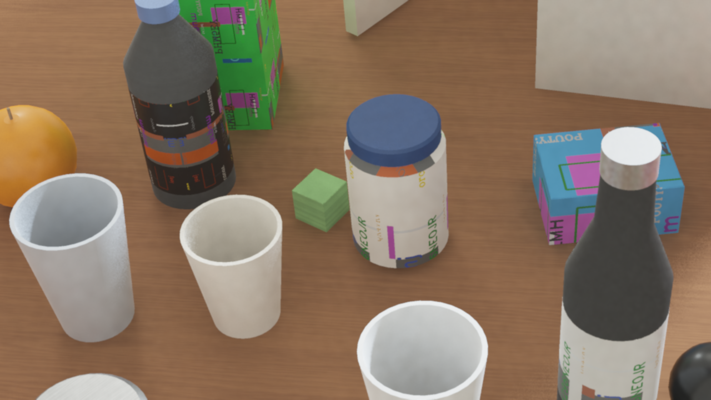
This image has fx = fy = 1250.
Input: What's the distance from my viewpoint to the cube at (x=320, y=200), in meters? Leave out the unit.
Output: 0.926
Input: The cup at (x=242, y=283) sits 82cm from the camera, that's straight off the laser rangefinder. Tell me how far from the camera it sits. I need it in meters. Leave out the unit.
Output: 0.82
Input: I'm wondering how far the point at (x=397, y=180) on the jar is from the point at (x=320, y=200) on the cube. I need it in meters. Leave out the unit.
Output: 0.098
